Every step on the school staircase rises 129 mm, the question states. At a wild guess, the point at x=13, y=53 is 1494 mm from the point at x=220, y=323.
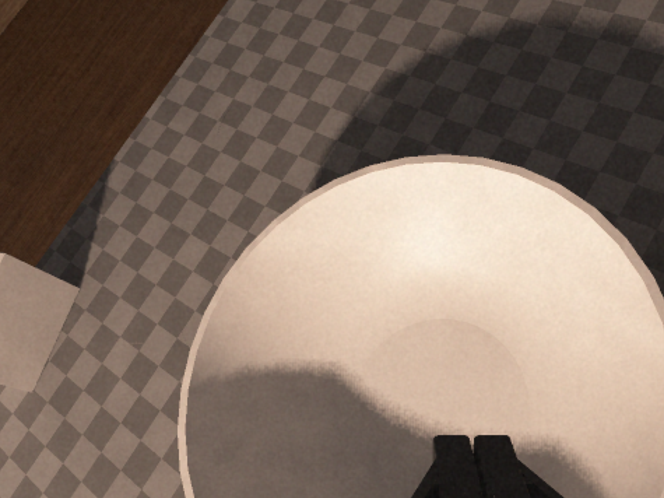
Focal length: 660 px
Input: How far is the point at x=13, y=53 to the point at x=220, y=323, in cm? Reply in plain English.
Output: Straight line: 183.6 cm.
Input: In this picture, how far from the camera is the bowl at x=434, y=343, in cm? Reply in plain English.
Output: About 24.5 cm from the camera.
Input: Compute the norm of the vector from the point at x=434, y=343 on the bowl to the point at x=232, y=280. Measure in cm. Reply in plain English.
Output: About 7.8 cm.
